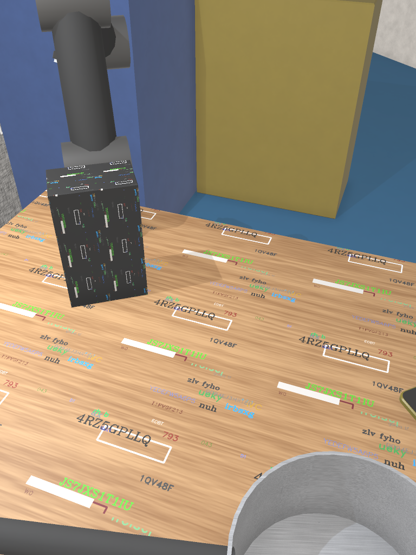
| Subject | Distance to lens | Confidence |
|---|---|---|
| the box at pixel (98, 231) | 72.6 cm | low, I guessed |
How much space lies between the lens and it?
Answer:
63.6 cm, roughly.
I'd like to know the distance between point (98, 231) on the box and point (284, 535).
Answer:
38.4 cm or so.
